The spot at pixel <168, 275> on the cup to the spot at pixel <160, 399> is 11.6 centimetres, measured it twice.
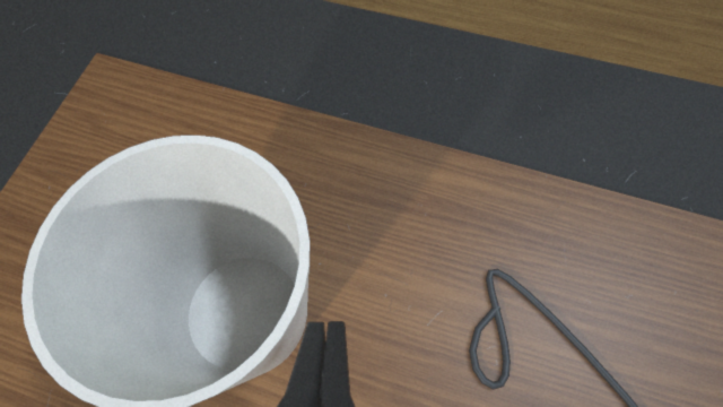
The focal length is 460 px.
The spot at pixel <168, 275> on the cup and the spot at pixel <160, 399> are 11.6 centimetres apart.
